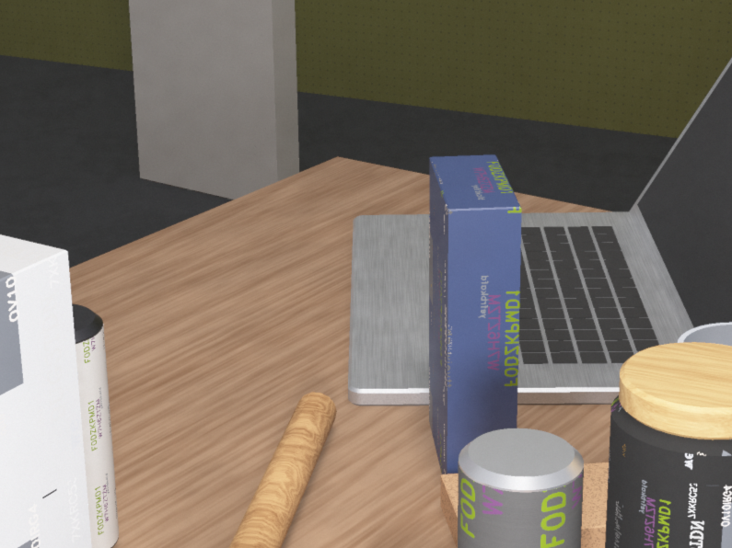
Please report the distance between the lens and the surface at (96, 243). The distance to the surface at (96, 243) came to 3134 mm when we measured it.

3134 mm

